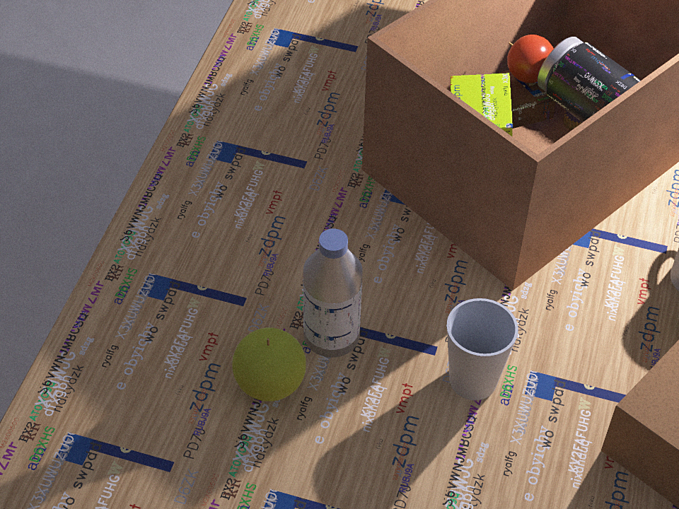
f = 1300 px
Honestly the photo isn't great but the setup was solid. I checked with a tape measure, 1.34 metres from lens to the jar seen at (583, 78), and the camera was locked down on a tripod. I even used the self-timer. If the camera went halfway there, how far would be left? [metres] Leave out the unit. 0.67
